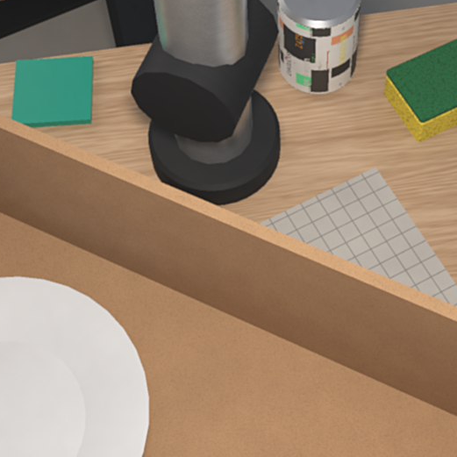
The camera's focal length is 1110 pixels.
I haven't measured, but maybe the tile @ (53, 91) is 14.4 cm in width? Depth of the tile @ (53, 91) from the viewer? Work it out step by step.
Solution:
Physical span: about 7.4 cm
Opposite edges: (13, 94), (92, 89)
Apparent span = sqrt((92 - 13)^2 + (94 - 89)^2) = 79 px
Depth = focal length * physical span / apparent span = 1110 * 7.4 / 79 = 104.0 cm
